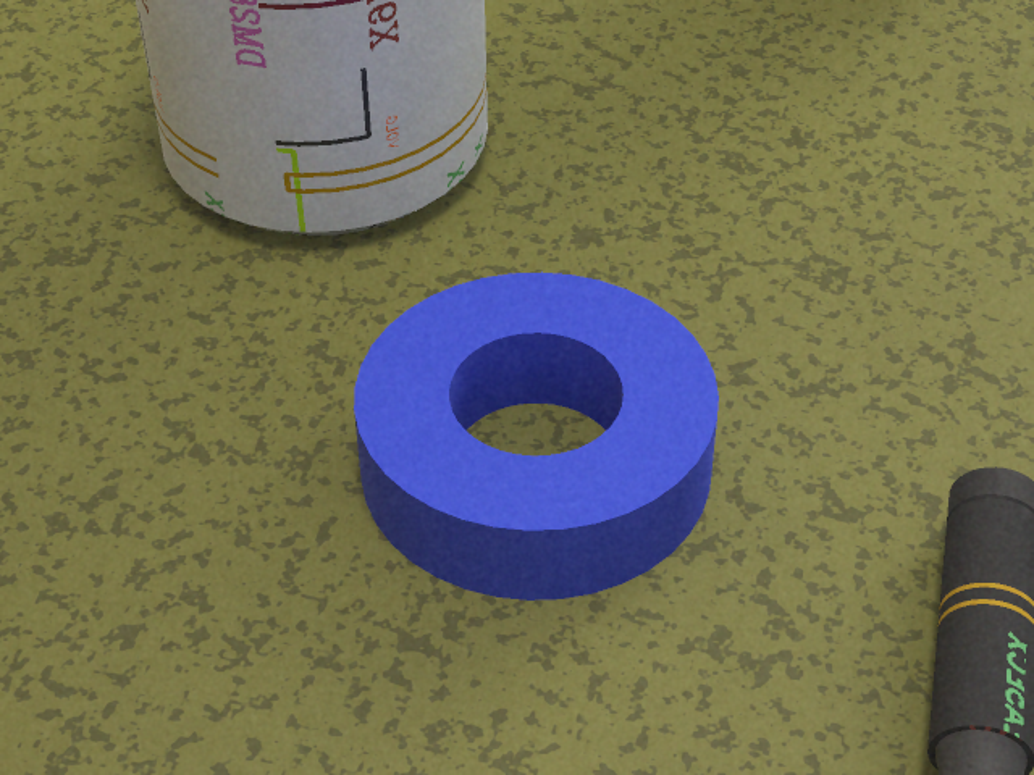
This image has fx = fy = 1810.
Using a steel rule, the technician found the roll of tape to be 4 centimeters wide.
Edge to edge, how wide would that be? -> 4 centimeters.
